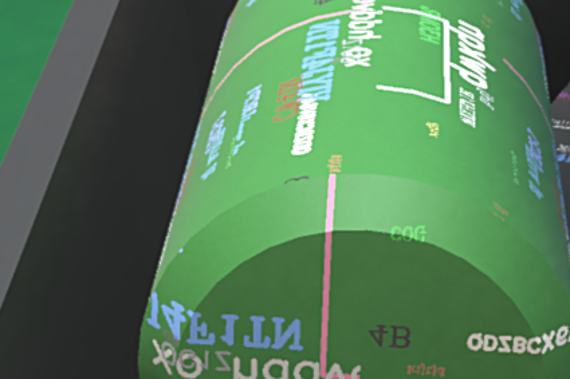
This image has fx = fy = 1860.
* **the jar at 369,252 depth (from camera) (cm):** 26.6
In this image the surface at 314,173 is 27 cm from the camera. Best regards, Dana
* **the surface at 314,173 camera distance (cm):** 27
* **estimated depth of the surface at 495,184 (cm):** 27.9
